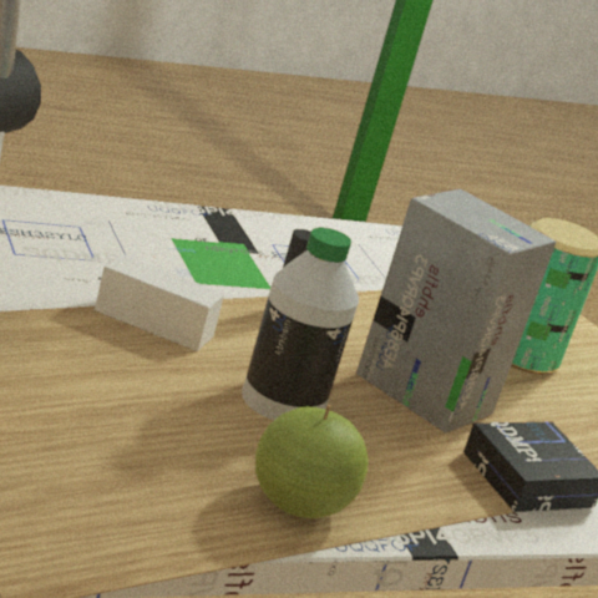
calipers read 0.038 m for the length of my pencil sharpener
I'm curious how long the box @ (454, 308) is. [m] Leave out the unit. 0.17
